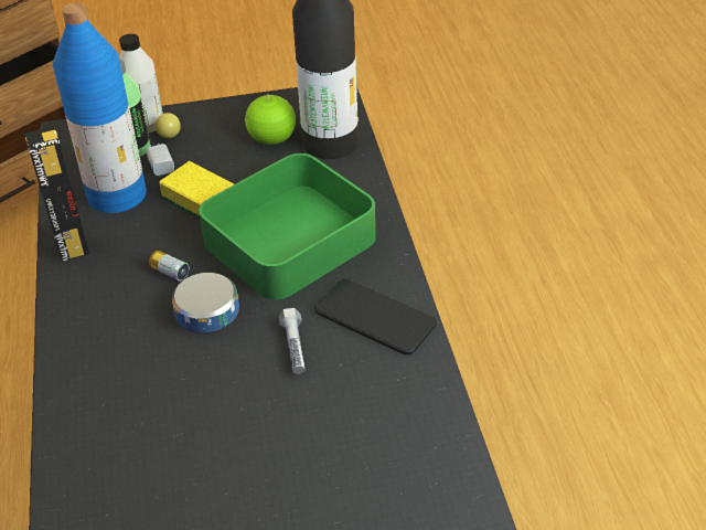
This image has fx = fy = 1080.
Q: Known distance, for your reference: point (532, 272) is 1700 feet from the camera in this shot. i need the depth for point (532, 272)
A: 1700 feet can't be right. It looks like about 7.8 feet.
